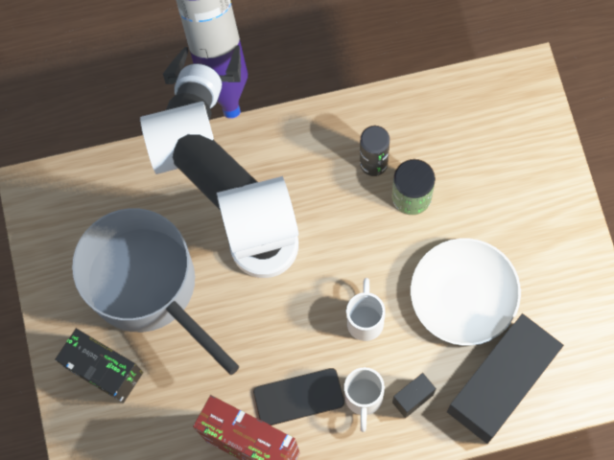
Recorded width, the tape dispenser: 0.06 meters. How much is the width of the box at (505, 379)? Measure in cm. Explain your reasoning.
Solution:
Depth ~ 217.8 cm
Edges: (483, 362), (525, 394)
Span in the image = sqrt((525 - 483)**2 + (394 - 362)**2) = 53 px
Focal length ~ 1280 px
Physical span = depth * span in the image / focal length = 217.8 * 53 / 1280 = 9.0 cm
